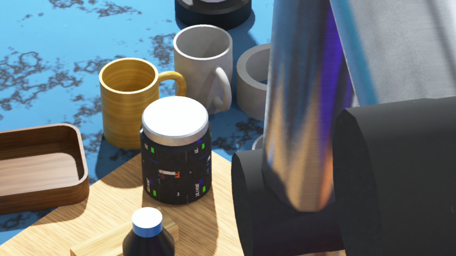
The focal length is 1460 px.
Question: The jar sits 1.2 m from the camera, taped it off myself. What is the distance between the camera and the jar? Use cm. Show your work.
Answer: Depth = 120.0 cm, as given
So the depth is 120.0 cm.
